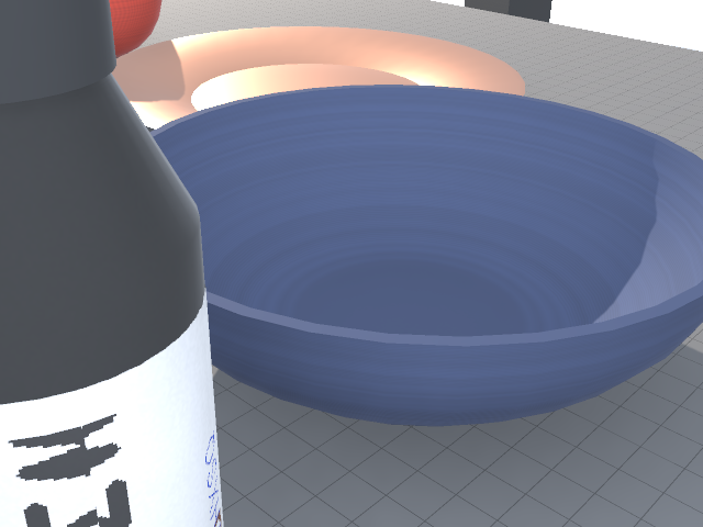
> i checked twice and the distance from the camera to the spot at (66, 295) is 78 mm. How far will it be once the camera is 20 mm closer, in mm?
58 mm
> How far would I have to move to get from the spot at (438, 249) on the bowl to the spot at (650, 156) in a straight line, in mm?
58 mm
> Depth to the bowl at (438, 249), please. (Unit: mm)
223 mm
